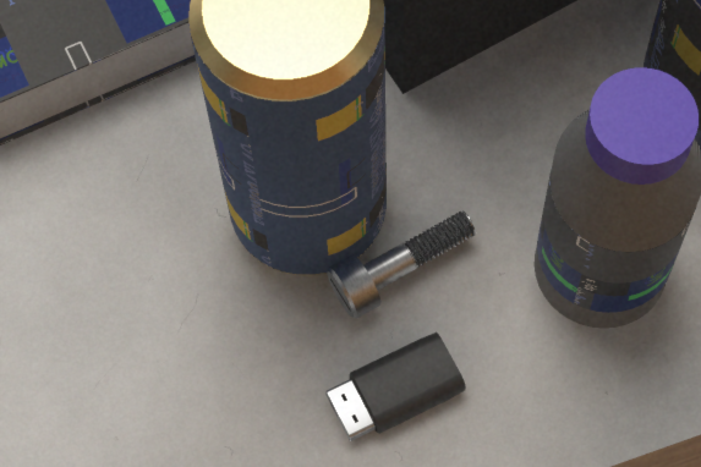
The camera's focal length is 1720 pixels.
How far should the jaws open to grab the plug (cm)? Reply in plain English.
I'd say 2.1 cm.
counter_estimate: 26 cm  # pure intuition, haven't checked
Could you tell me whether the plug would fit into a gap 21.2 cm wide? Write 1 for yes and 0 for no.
1
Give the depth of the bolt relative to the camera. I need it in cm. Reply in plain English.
The camera is 55.8 cm from the bolt.
